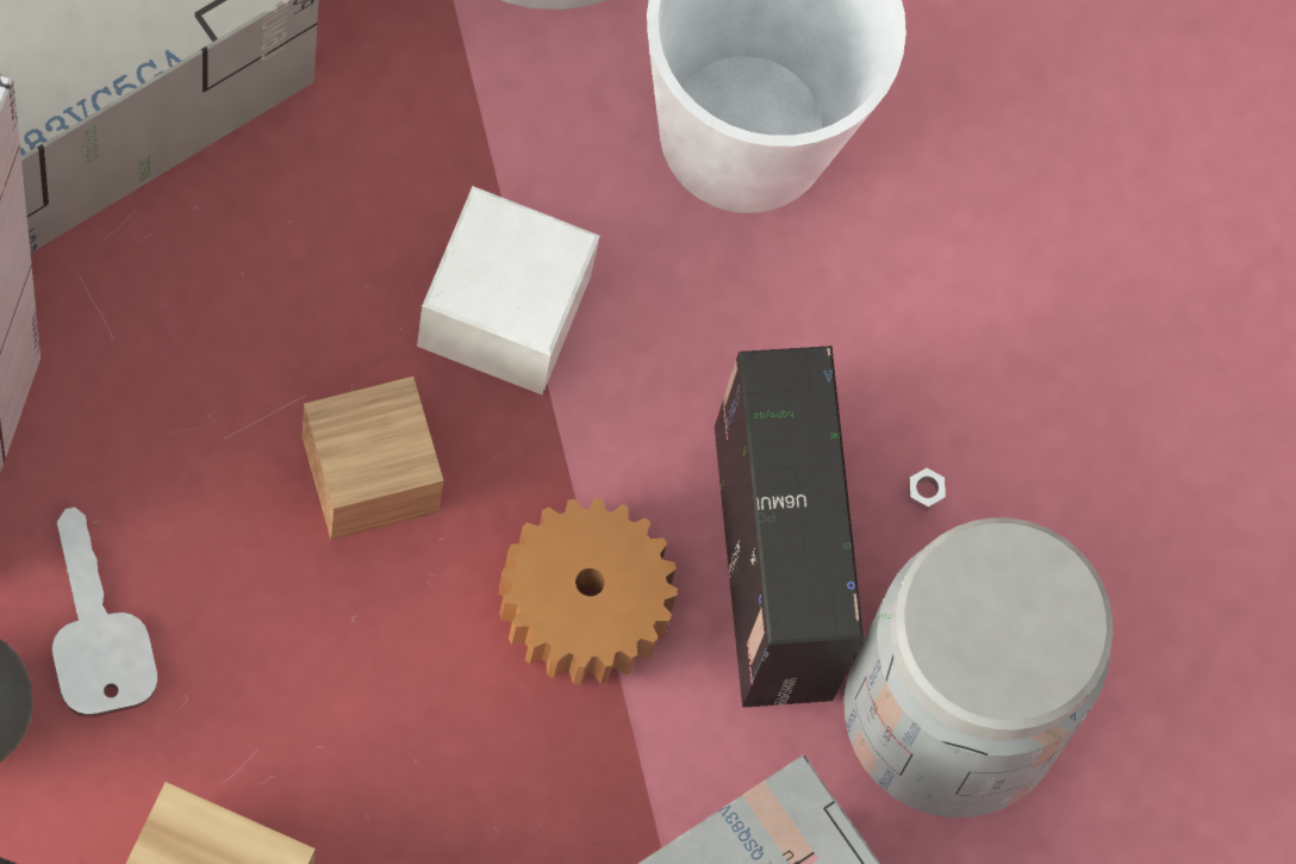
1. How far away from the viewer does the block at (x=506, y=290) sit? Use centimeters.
136
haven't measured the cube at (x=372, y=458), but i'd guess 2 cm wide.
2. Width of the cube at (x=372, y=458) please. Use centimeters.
3
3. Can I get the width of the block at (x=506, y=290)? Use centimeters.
4
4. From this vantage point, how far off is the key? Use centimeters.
135
